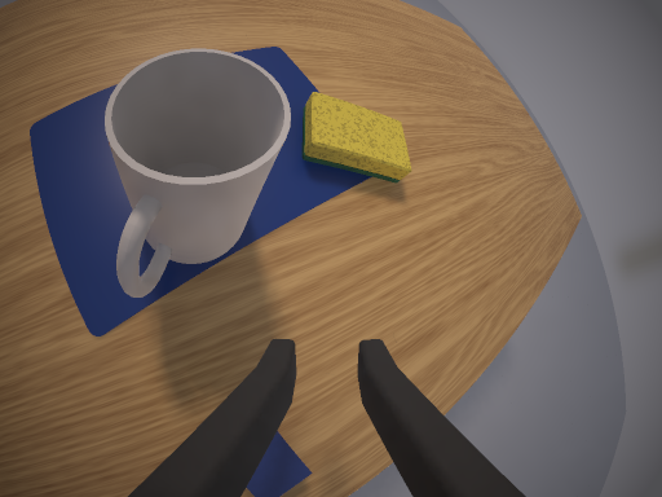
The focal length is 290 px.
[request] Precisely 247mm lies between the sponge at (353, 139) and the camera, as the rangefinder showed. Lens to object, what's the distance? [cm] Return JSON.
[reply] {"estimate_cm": 24.7}
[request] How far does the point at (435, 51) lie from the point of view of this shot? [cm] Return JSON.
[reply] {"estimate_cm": 50.1}
